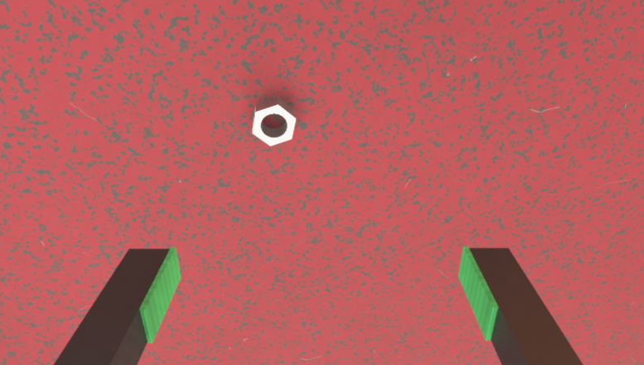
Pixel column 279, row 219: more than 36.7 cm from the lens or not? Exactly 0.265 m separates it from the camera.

no

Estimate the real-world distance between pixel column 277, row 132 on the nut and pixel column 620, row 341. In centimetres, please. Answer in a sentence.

Going straight from pixel column 277, row 132 on the nut to pixel column 620, row 341 covers 35.5 cm.

